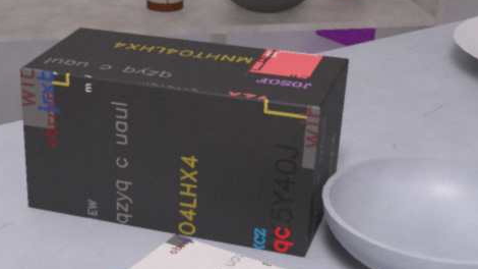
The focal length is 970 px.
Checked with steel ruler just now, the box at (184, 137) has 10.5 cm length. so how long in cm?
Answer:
10.5 cm.
